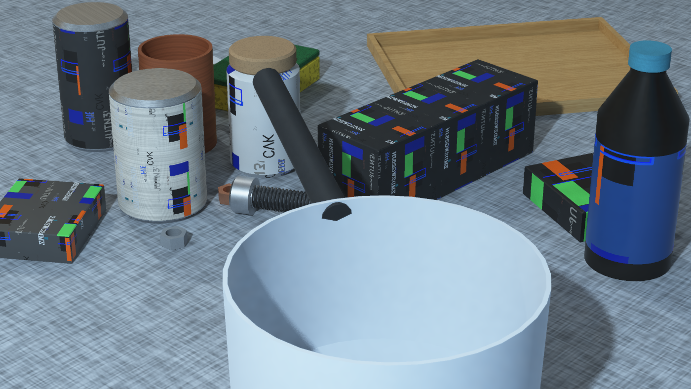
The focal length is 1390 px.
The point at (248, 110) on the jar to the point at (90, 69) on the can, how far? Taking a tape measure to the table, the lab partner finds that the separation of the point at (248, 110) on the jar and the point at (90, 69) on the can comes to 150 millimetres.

150 millimetres

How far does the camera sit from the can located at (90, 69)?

1216 millimetres

